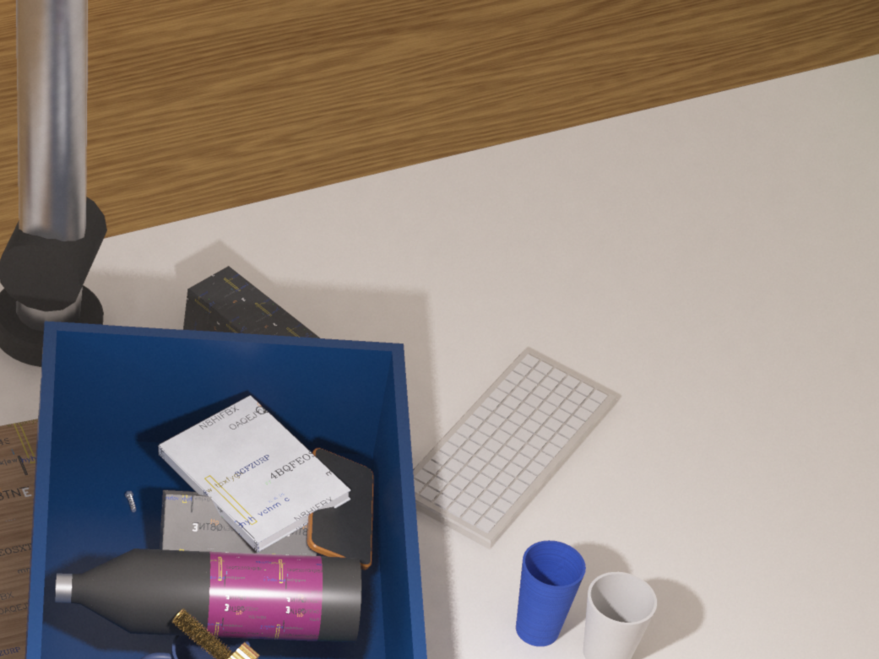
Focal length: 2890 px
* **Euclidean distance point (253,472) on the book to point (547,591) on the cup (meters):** 0.34
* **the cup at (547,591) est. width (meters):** 0.06
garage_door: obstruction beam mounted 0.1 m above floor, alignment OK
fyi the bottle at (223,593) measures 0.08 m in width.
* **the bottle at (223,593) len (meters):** 0.32
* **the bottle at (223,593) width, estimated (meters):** 0.08
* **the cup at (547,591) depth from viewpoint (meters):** 3.16
